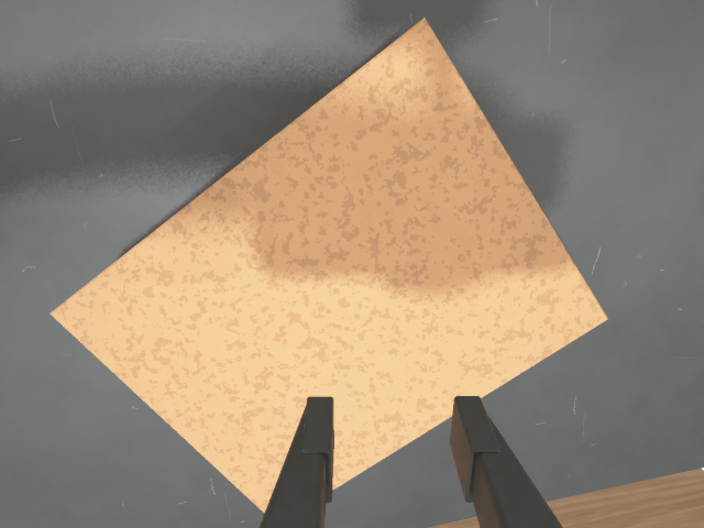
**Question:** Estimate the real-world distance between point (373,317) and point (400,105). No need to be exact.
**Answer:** Estimated: 9 cm.

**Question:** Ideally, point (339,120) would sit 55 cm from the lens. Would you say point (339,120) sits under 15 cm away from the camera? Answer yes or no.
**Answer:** No.

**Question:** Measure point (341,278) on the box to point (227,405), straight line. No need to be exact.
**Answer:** It's about 9 cm.

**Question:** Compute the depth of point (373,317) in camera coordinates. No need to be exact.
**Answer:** Around 23 cm.

